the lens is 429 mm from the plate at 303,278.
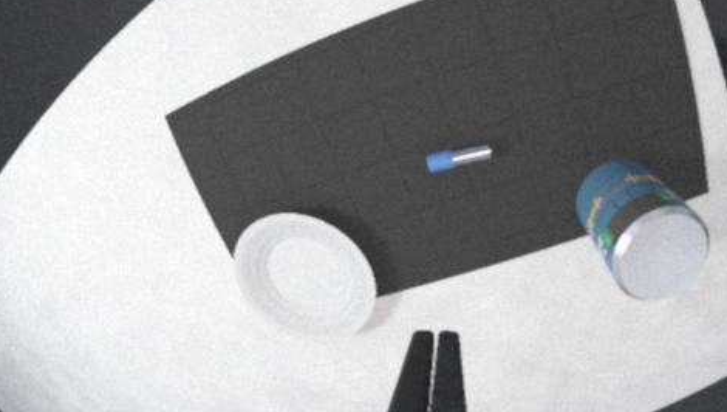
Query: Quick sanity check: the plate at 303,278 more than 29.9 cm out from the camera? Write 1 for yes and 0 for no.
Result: 1
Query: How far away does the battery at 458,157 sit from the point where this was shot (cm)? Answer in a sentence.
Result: It's 34.1 cm away.
